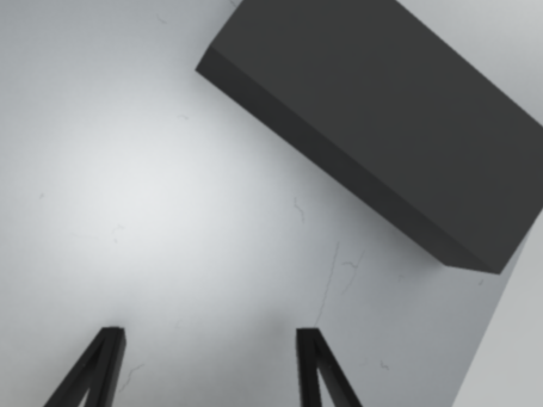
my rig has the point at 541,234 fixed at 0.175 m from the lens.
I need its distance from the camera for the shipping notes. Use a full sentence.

The range from the camera to the point at 541,234 is 0.175 m.

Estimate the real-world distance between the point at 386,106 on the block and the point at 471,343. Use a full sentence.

Measured in 3D, the distance from the point at 386,106 on the block to the point at 471,343 is 0.072 m.

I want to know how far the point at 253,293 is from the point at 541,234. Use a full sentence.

The straight-line distance between the point at 253,293 and the point at 541,234 is 0.083 m.

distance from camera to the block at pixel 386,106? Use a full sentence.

The z-distance from the camera to the block at pixel 386,106 is 0.136 m.

